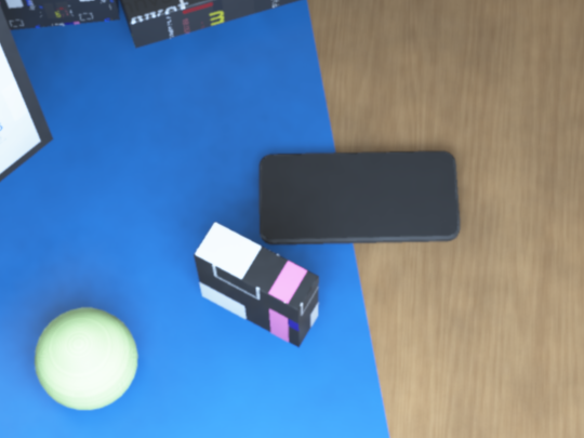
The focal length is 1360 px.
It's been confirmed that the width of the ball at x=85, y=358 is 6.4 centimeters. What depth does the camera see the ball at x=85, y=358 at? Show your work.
Real size ~ 6.4 cm (given)
Endpoints: (35, 359), (136, 359)
Apparent size = 136 - 35 = 101 px
Depth = focal length * real size / apparent size = 1360 * 6.4 / 101 = 86.2 cm
